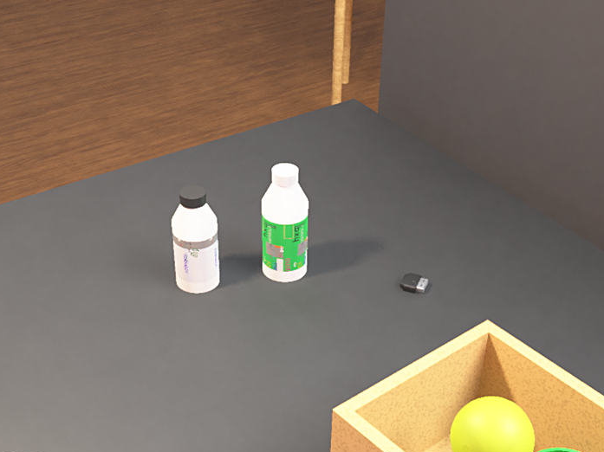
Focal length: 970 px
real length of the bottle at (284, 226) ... 14.5cm
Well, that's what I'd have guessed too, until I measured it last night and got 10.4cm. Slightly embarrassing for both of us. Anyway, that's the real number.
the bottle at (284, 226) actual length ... 10.4cm
